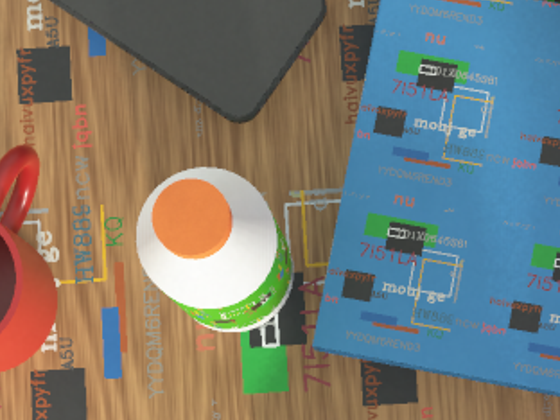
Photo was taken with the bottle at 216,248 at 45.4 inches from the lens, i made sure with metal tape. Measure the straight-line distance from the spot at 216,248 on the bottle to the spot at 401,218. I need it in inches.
I get 8.4 inches.

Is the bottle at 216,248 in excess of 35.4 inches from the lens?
Yes

